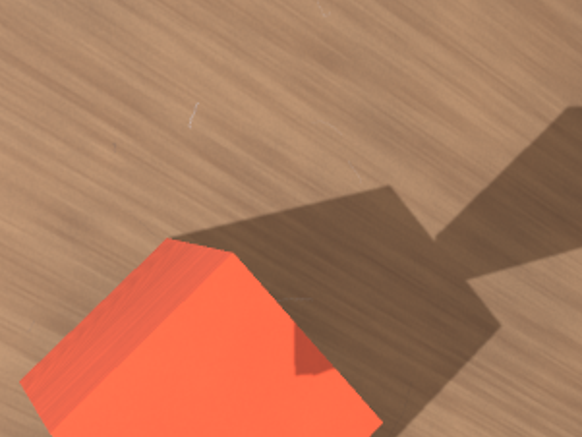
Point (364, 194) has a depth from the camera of 25.9 cm.
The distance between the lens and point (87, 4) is 23 cm.
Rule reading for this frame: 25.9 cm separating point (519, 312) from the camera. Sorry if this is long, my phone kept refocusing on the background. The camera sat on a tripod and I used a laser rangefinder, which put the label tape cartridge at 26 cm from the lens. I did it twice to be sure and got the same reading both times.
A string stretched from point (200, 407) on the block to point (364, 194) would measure 8.3 cm.
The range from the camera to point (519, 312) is 25.9 cm.
